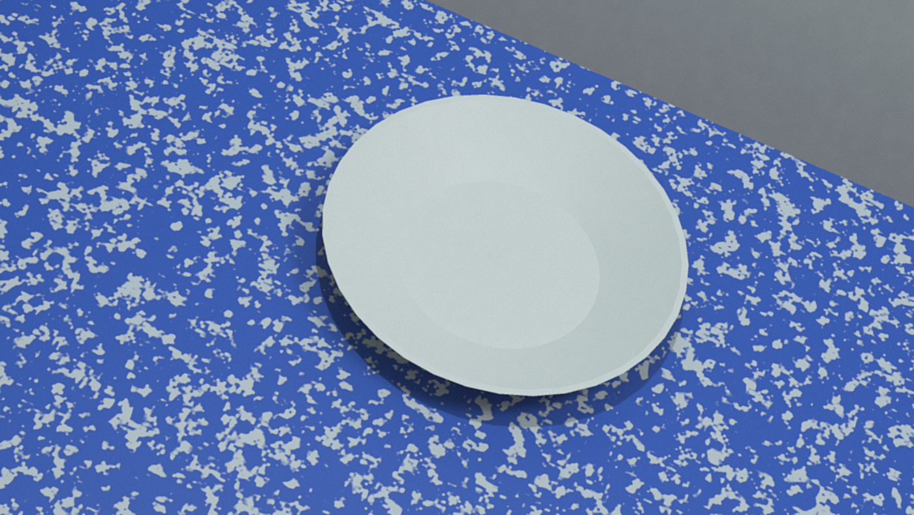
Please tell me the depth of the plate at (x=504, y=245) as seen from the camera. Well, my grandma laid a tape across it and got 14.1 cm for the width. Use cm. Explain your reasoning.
Physical size = 14.1 cm (your figure)
Edge pixels: (324, 204), (685, 286)
Apparent size = √((685 − 324)² + (286 − 204)²) = 370 px
Focal length ≈ 2060 px
Depth = focal length × physical size ÷ apparent size = 2060 × 14.1 ÷ 370 = 78.5 cm
